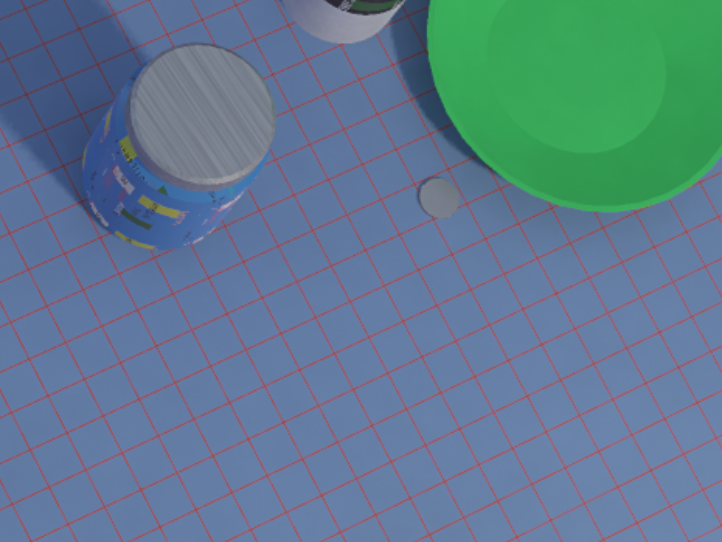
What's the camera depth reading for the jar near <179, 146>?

The camera sees the jar near <179, 146> at a depth of 1.68 metres.

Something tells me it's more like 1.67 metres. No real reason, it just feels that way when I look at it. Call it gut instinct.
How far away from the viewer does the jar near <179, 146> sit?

The distance from the camera to the jar near <179, 146> is 1.68 metres.

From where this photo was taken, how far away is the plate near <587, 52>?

The distance between the lens and the plate near <587, 52> is 1.86 metres.

